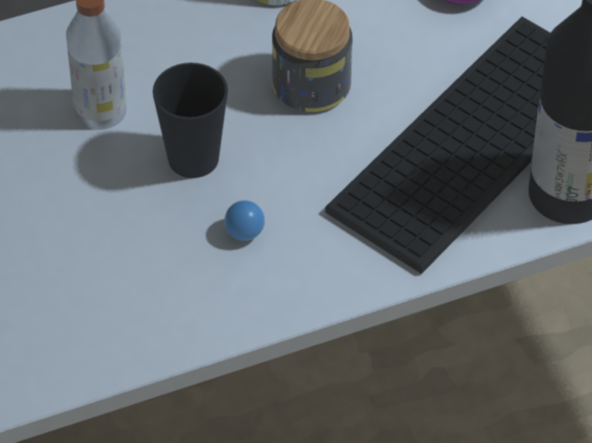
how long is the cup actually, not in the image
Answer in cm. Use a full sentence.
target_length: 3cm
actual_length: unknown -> The true length of the cup, not its pixel size, is 12 centimetres.
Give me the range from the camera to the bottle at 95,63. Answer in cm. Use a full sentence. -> Measured from the camera, the bottle at 95,63 is 253 centimetres away.
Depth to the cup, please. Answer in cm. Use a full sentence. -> The depth at the cup is 258 centimetres.
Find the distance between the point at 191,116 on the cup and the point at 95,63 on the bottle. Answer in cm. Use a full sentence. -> From the point at 191,116 on the cup to the point at 95,63 on the bottle it is 12 centimetres.
